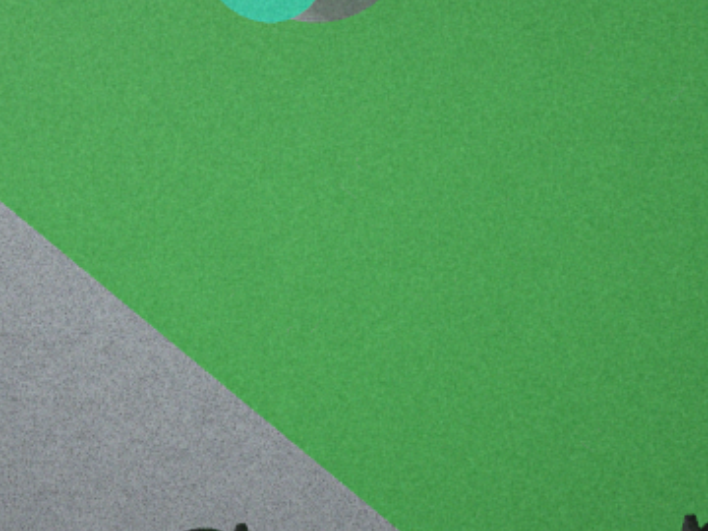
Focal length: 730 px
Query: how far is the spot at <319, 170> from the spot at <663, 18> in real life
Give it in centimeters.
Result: 21.8 cm.
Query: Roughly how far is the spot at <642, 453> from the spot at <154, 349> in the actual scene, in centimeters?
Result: 141.1 cm.
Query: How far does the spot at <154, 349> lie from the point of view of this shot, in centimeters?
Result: 179.7 cm.
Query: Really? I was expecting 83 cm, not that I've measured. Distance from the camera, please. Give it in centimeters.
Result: 179.7 cm.
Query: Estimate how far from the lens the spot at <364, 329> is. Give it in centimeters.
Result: 51.5 cm.
